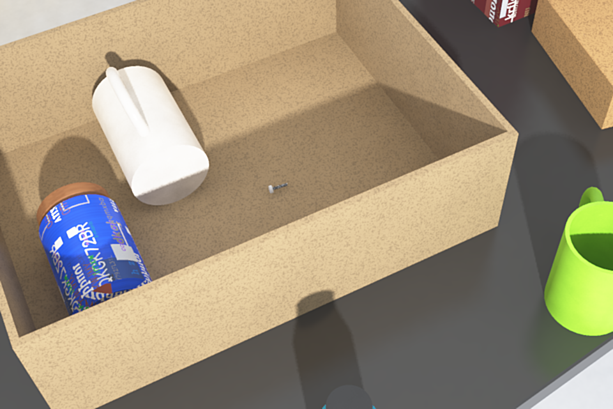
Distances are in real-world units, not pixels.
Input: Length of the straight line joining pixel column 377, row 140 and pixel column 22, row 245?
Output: 33.9 centimeters.
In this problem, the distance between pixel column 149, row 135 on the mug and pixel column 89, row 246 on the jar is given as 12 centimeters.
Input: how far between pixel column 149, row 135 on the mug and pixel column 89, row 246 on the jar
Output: 12 centimeters.
